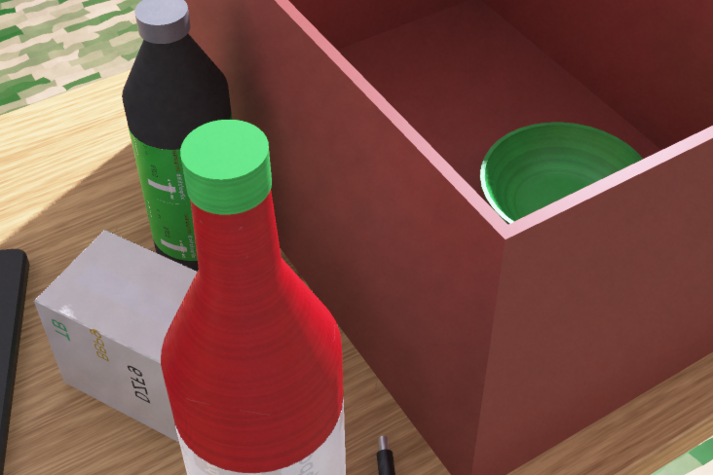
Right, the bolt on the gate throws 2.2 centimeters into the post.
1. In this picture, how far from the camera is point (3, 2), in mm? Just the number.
2198
